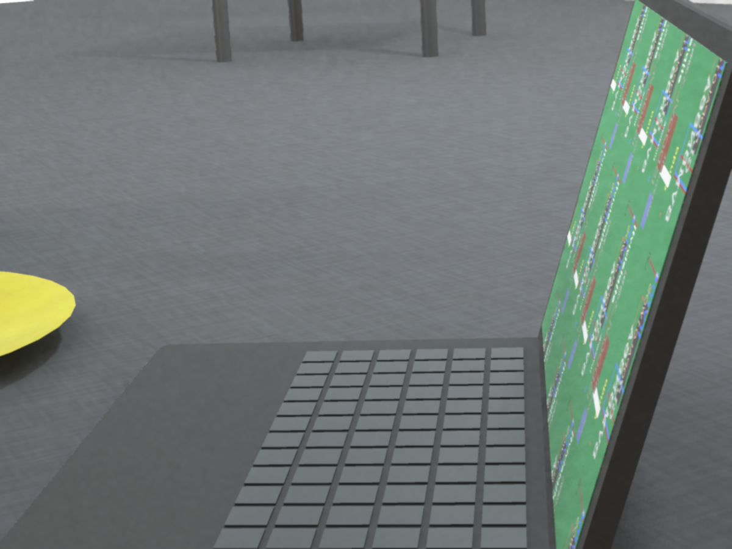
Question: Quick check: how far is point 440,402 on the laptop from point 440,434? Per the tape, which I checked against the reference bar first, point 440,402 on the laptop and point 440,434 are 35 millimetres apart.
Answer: 35 millimetres.

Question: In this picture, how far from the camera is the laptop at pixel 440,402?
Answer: Around 578 millimetres.

